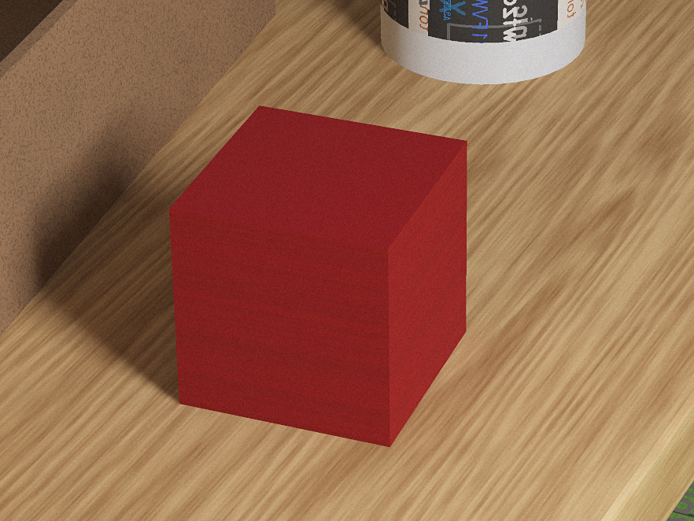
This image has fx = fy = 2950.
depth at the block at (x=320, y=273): 0.759 m
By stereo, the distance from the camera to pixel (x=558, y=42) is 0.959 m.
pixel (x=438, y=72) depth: 0.958 m
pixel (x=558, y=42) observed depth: 0.959 m
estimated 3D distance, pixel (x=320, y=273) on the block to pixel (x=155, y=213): 0.139 m
